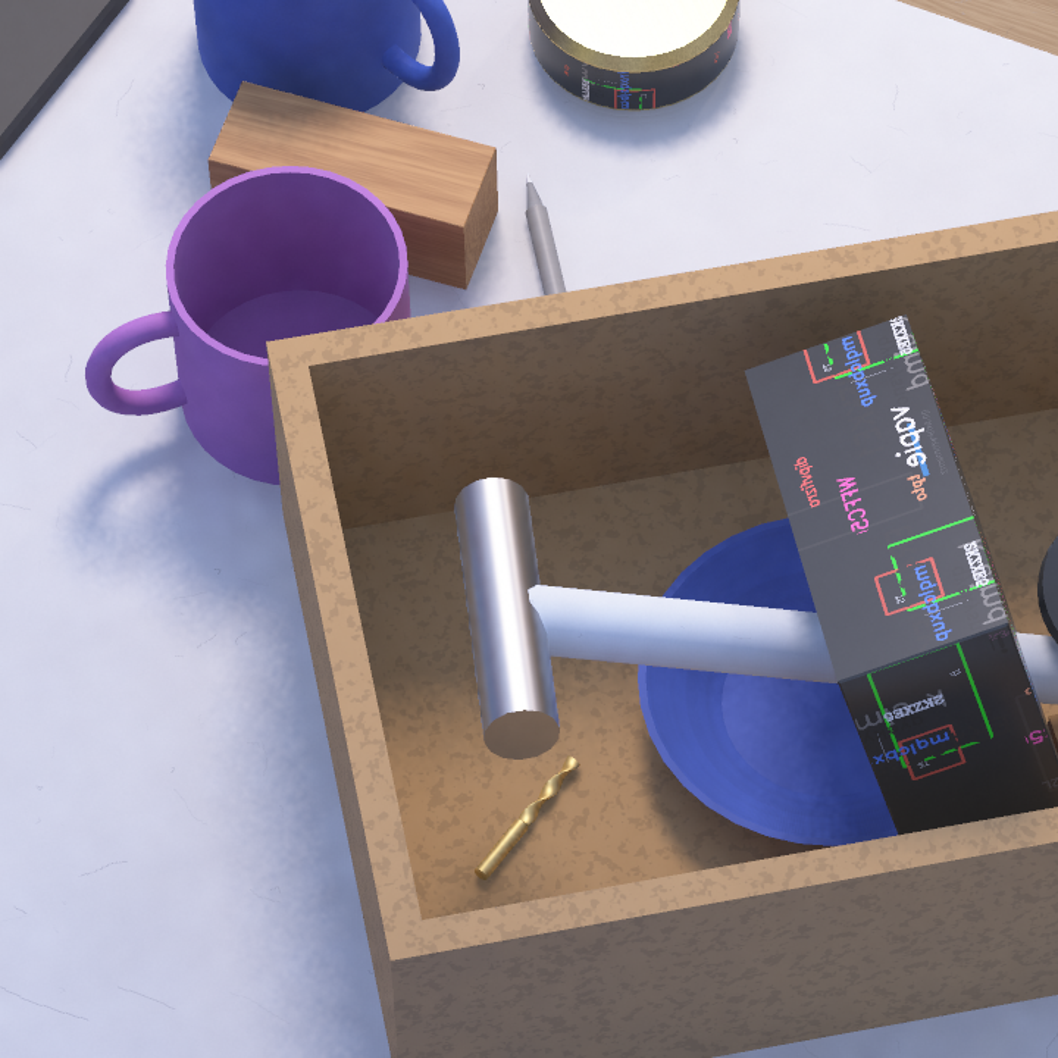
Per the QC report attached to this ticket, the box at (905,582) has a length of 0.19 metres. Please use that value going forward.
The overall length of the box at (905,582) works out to 0.19 metres.
